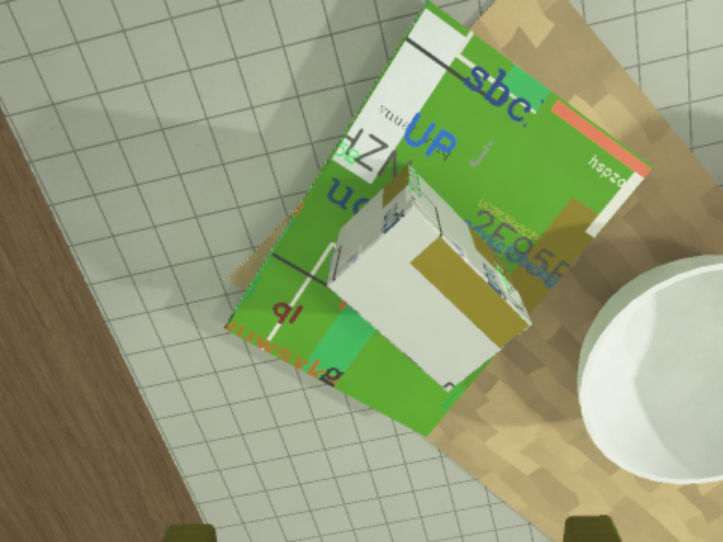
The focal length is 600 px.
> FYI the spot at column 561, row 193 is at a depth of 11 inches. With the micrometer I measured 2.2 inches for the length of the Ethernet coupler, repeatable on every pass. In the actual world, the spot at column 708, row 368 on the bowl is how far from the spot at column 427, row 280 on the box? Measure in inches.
Approx. 8.1 inches
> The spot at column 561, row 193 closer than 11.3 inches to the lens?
Yes
